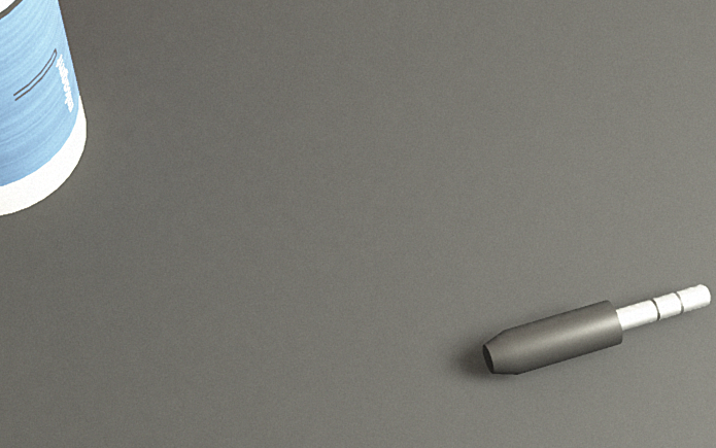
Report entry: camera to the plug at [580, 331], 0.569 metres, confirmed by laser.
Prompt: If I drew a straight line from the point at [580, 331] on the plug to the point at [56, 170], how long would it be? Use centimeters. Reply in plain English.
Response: Going straight from the point at [580, 331] on the plug to the point at [56, 170] covers 22.3 centimetres.

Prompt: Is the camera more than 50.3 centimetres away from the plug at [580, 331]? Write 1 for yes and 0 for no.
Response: 1

